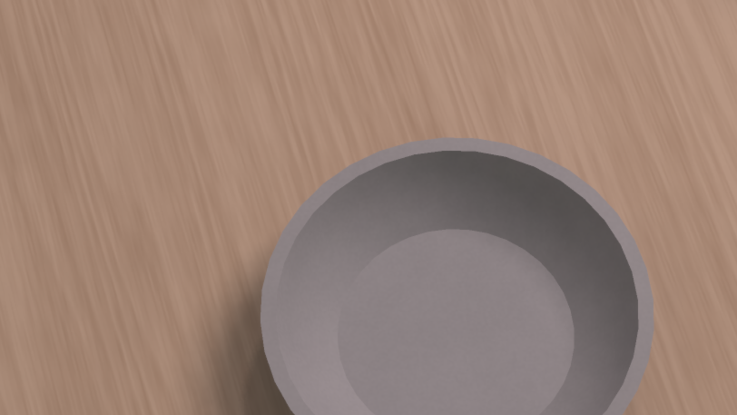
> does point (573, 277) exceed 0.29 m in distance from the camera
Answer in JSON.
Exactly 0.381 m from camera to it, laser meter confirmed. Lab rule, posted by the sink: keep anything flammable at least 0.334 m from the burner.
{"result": true}
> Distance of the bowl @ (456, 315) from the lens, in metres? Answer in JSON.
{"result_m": 0.38}
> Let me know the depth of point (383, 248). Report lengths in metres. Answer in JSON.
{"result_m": 0.385}
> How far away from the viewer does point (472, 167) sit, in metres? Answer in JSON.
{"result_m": 0.384}
